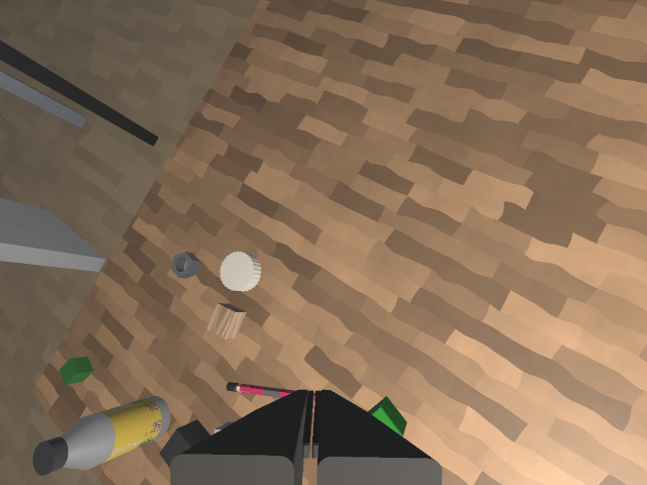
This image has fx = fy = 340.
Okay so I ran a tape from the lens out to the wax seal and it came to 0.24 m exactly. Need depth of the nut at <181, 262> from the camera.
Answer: 0.485 m.
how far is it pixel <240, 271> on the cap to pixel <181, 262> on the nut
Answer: 0.106 m.
